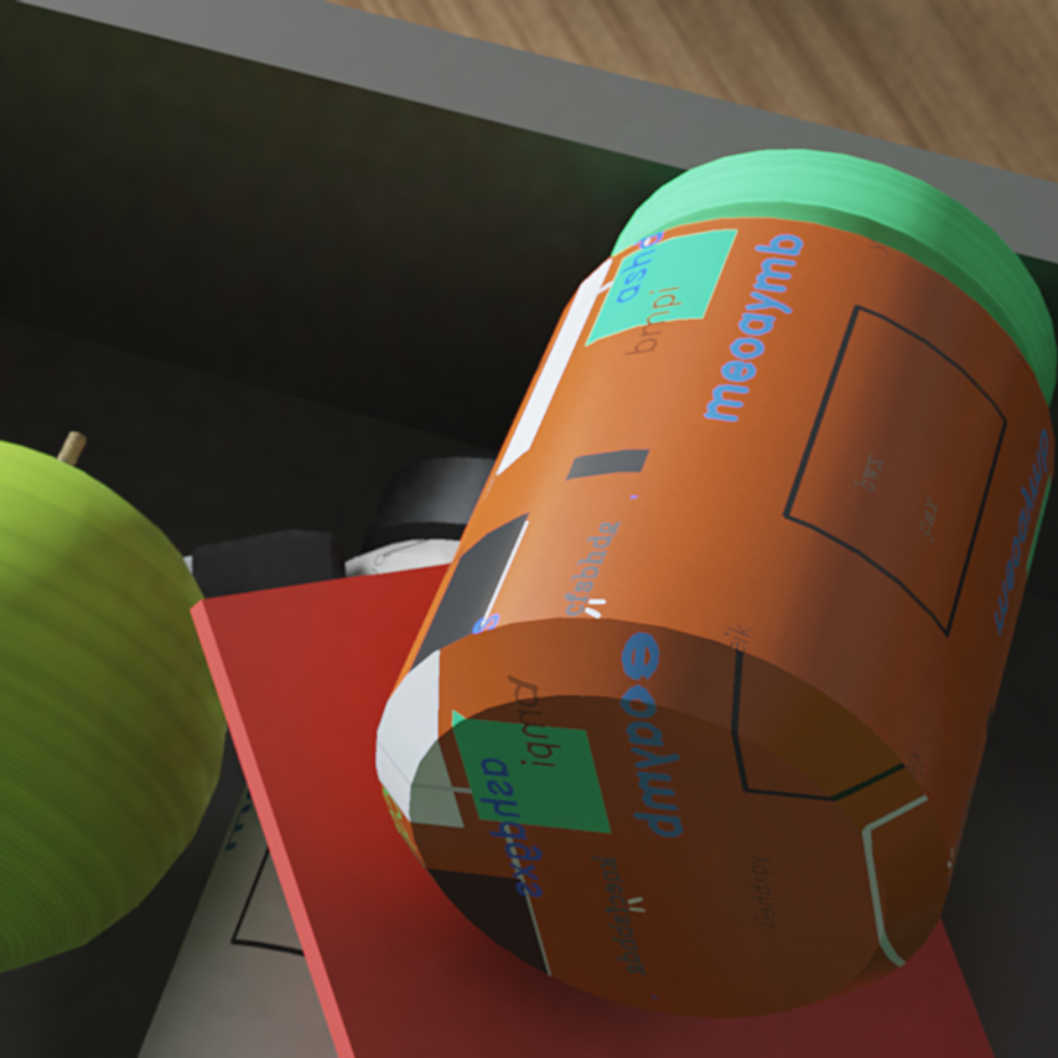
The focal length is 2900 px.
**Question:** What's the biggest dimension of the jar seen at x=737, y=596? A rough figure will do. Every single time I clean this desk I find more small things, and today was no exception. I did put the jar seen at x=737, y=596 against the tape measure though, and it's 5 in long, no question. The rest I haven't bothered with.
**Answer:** 5 in end to end.

